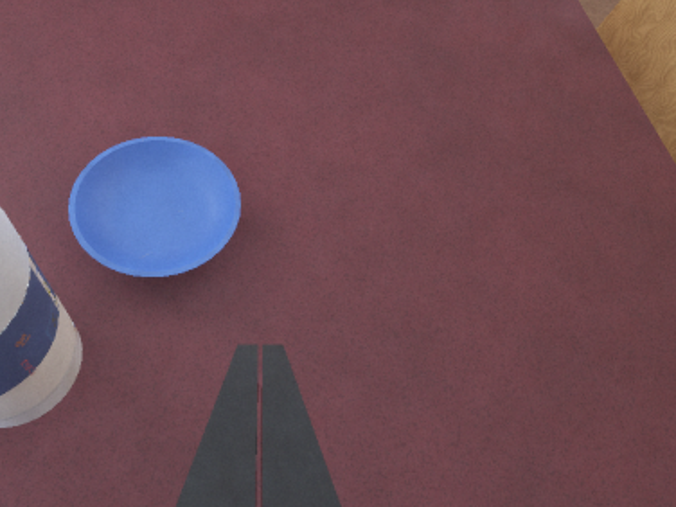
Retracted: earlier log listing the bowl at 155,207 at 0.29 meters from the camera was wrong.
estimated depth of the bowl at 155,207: 0.25 meters
